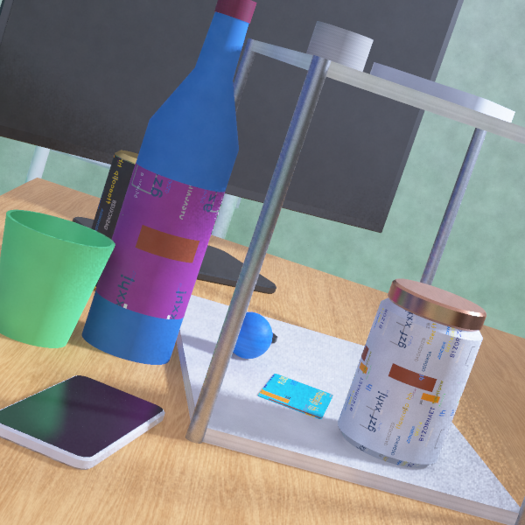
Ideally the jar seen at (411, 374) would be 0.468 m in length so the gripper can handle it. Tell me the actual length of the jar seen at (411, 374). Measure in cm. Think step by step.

Depth ≈ 90.1 cm
Edges: (379, 459), (442, 290)
Apparent size = √((442 - 379)² + (459 - 290)²) = 180 px
Focal length ≈ 1200 px
True size = depth × apparent size / focal length = 90.1 × 180 / 1200 = 13.5 cm
